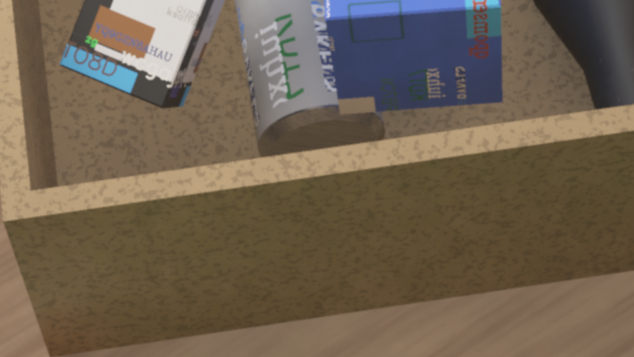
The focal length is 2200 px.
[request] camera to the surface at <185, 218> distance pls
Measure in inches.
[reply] 32 inches
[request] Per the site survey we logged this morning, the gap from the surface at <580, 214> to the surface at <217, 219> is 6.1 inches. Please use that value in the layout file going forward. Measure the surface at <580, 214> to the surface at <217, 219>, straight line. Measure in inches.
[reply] 6.1 inches
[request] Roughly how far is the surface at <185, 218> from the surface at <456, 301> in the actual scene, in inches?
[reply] 6.1 inches
